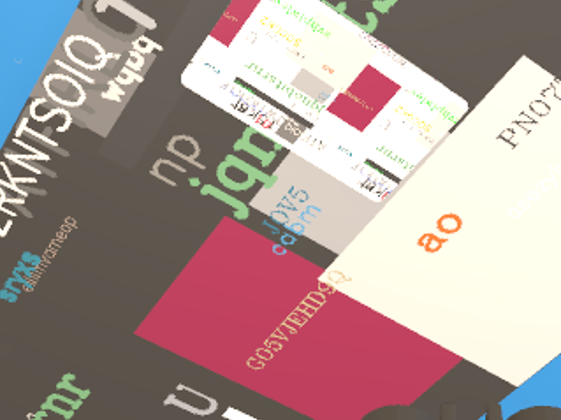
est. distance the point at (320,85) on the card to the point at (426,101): 3.7 cm
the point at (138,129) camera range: 31 cm
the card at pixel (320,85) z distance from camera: 28.8 cm
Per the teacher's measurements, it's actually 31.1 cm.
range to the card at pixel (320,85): 31.1 cm
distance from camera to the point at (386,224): 34.8 cm
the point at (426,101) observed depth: 30.9 cm
